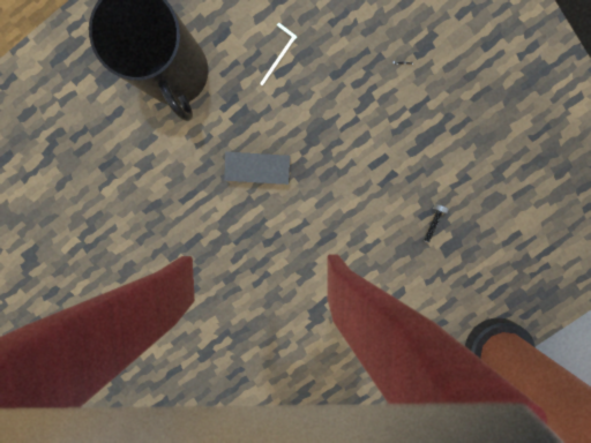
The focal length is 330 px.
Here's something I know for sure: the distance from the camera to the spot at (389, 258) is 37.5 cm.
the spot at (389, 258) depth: 37.5 cm.
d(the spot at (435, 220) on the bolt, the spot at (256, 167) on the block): 19.9 cm.
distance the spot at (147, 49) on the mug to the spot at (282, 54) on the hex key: 14.1 cm.
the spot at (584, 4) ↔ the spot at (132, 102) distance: 61.1 cm.
